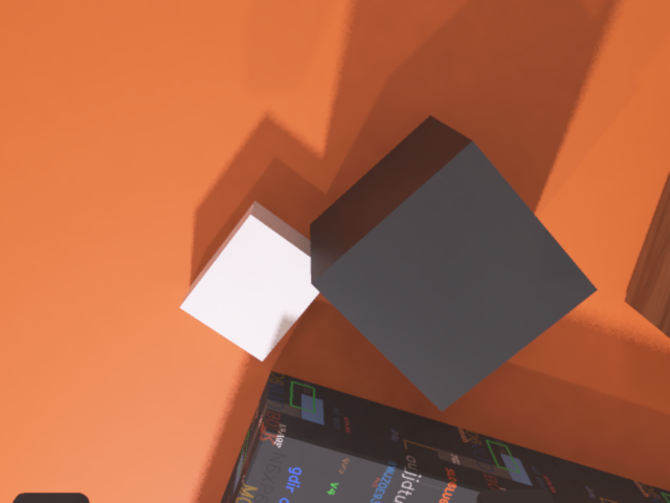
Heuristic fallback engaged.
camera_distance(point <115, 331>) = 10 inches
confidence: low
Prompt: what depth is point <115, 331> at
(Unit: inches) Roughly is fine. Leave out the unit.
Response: 7

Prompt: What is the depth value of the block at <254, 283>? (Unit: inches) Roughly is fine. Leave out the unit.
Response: 7

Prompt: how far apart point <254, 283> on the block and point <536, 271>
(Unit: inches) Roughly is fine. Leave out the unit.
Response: 3

